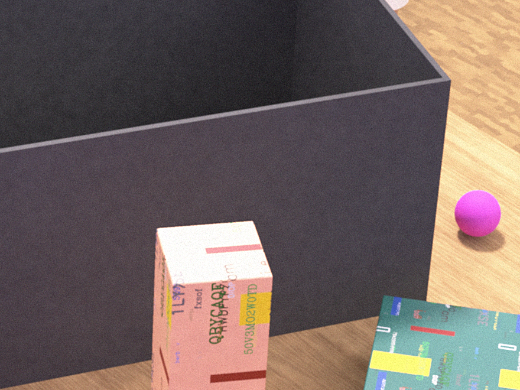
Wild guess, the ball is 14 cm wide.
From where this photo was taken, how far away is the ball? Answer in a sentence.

Relative to the camera, the ball sits at a depth of 201 cm.

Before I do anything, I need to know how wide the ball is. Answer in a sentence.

Width-wise, the ball comes in at 4 cm.

